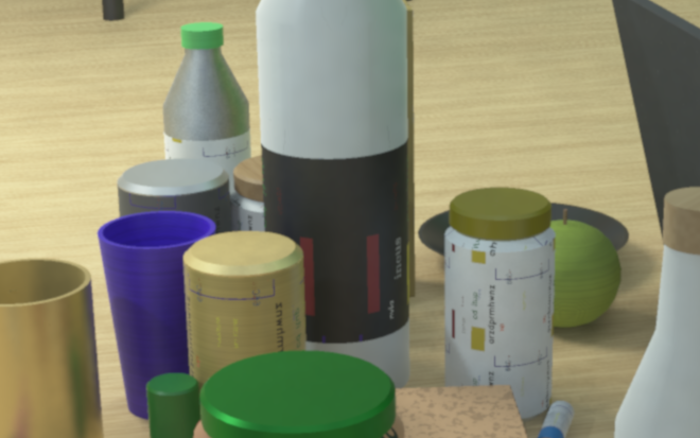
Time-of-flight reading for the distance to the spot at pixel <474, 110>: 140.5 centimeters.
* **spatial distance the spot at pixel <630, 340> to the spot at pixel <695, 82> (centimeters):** 16.3
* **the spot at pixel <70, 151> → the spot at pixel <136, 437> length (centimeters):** 53.5
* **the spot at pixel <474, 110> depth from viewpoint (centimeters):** 140.5
